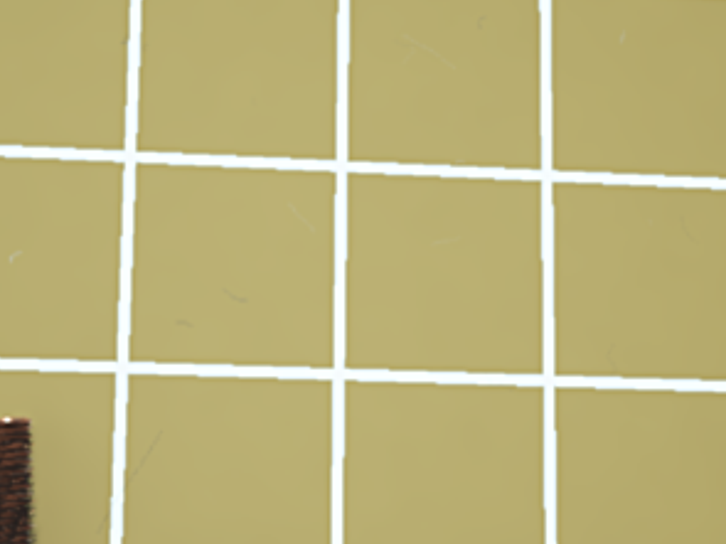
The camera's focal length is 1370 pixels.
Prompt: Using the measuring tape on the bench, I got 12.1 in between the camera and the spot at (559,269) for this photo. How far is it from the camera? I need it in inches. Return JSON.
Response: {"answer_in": 12.1}

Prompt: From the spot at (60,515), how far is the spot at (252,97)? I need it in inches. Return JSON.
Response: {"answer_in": 4}

